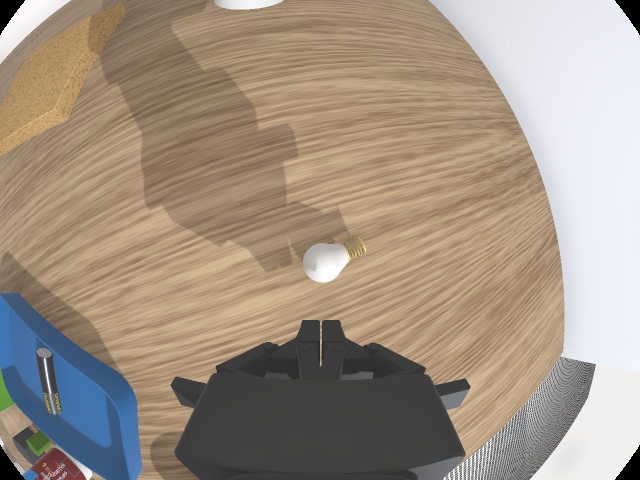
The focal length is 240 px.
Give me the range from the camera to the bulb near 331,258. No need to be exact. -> It's 13 cm away.
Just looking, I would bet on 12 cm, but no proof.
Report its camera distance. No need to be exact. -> Roughly 13 cm from the viewpoint.
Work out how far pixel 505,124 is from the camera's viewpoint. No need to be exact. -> Roughly 21 cm from the viewpoint.
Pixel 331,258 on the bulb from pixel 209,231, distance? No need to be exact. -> 8 cm
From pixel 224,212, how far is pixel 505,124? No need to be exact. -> approx 33 cm
